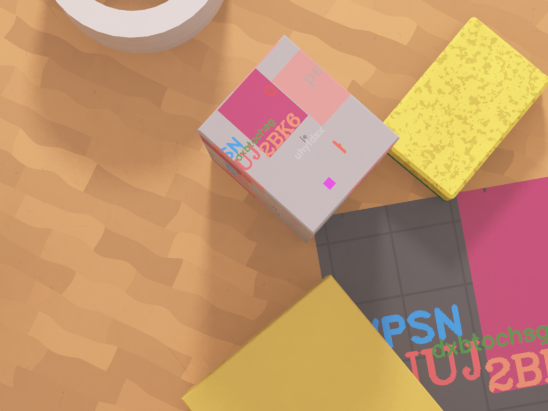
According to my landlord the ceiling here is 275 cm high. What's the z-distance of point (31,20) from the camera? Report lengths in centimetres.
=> 73.4 cm
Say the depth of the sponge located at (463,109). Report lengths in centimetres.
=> 70.4 cm
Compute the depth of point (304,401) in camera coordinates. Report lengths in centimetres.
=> 65.6 cm
